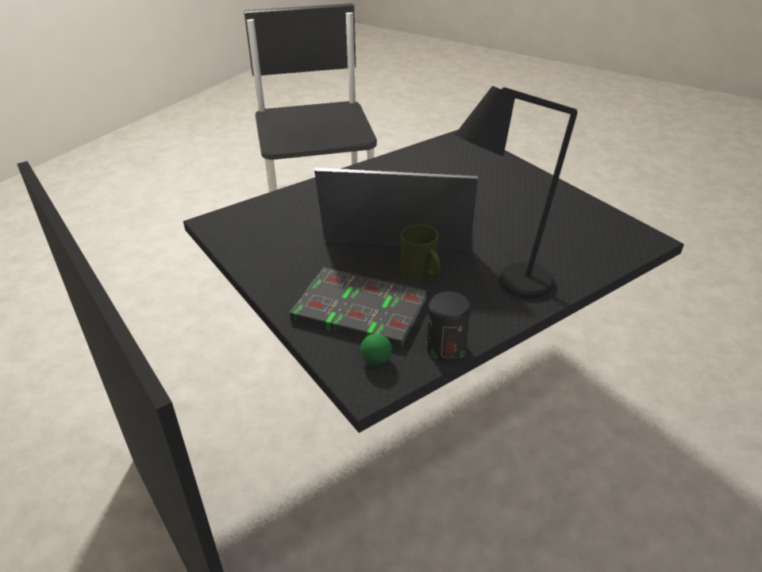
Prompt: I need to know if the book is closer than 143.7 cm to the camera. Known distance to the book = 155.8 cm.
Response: No

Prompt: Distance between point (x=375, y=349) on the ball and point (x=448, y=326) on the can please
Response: 16.3 cm

